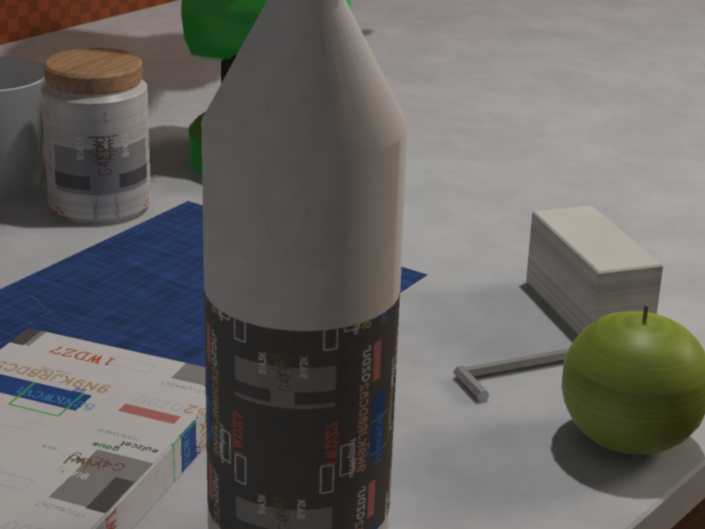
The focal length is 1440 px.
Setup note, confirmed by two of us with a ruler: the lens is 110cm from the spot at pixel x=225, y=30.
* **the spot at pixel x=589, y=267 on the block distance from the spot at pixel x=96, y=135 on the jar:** 36.9cm
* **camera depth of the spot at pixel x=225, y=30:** 110cm
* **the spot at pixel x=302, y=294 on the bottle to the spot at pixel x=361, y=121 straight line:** 7.5cm
